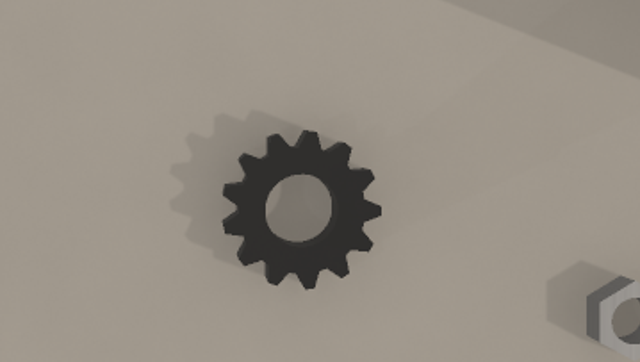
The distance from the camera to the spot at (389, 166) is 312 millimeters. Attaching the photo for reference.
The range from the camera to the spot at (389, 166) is 312 millimeters.
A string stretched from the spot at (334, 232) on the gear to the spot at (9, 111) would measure 102 millimeters.
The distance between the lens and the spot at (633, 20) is 318 millimeters.
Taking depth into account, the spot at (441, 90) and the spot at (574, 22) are 44 millimeters apart.
